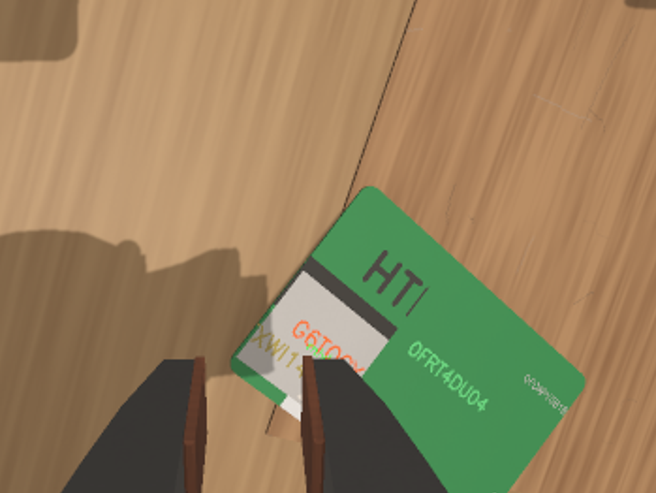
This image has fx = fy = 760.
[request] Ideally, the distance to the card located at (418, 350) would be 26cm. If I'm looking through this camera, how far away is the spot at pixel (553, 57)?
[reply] Estimated at 19cm.
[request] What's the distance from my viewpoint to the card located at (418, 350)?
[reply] Looks like 18.8cm.
